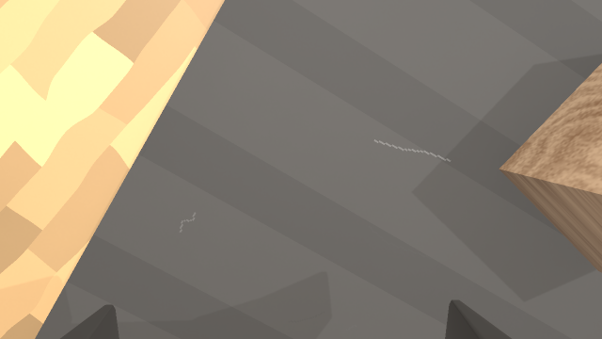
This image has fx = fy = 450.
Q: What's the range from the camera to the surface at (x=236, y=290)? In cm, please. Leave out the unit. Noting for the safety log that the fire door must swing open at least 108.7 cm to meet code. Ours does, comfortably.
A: 15.1
